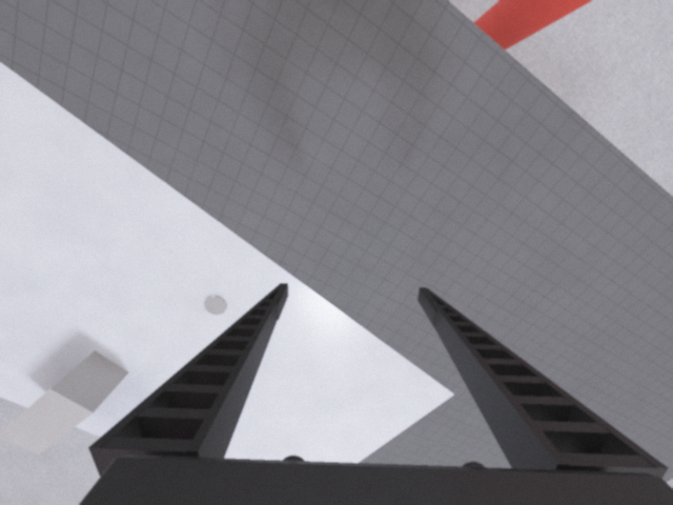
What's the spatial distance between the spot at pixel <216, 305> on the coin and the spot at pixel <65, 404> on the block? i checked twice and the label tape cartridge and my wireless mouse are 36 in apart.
Roughly 6.2 in.

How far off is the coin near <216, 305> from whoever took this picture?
Roughly 9.7 in.

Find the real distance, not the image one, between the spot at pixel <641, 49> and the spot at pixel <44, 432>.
Roughly 71.2 in.

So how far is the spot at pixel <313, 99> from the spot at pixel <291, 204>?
Roughly 3.2 in.

